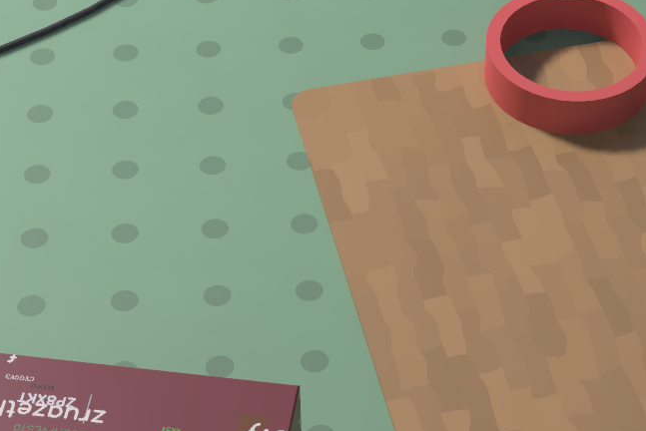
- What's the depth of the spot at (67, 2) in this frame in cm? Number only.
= 117.6
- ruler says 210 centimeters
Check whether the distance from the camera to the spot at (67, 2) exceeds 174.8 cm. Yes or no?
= Yes
